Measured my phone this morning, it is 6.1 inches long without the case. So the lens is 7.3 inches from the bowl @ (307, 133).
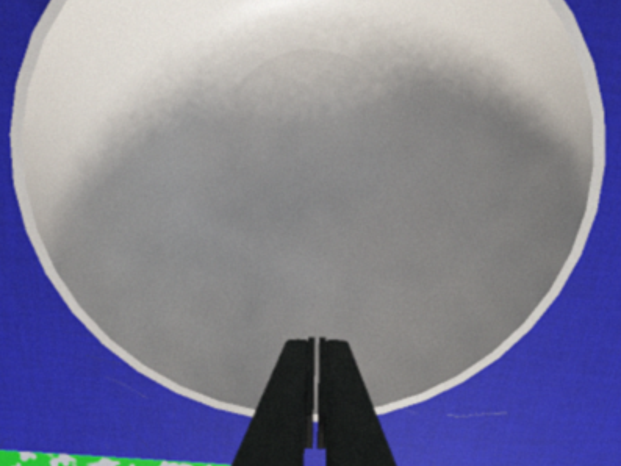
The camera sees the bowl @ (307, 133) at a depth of 7.3 inches.
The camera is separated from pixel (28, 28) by 6.9 inches.
